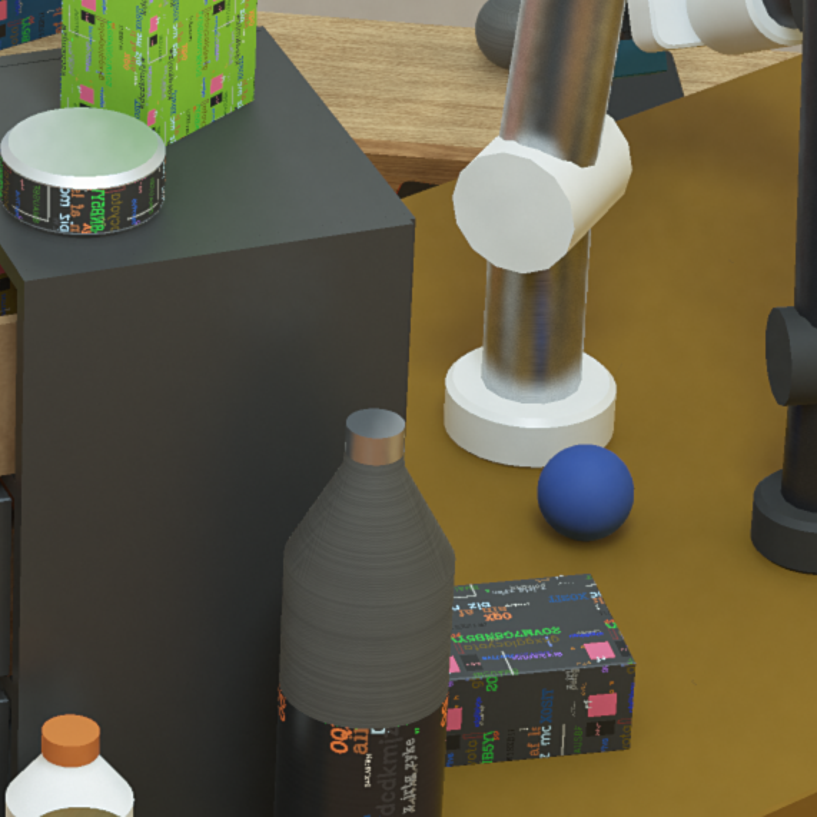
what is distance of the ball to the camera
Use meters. 3.68
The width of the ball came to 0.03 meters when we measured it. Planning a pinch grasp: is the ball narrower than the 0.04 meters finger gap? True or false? True.
